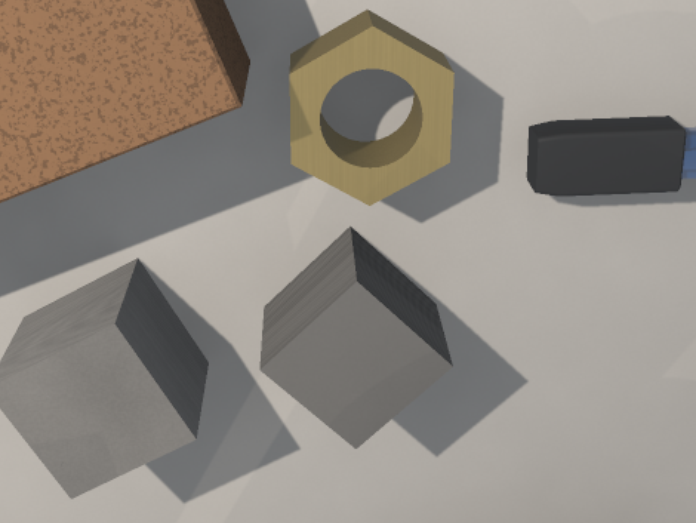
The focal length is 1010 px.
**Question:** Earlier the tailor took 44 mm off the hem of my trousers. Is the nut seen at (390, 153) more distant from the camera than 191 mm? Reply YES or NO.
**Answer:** YES

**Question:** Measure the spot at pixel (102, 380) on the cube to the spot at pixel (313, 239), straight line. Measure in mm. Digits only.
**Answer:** 67

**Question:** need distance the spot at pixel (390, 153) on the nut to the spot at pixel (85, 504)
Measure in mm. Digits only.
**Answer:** 146

